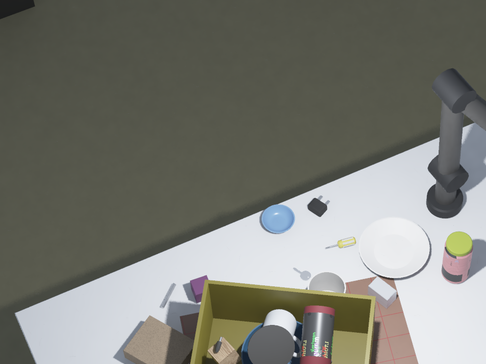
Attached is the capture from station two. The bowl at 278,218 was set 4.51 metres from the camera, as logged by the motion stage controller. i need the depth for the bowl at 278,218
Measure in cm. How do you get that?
Depth: about 451.0 cm (given)
Answer: 451.0 cm
